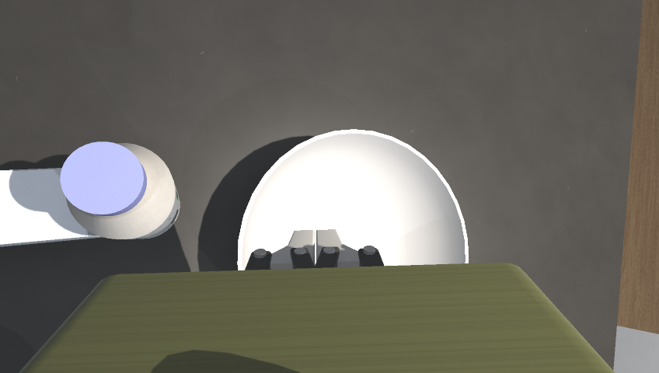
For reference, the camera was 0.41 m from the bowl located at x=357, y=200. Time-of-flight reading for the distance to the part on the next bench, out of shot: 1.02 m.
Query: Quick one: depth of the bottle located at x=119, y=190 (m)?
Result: 0.19
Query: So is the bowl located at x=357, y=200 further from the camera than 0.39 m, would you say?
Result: yes
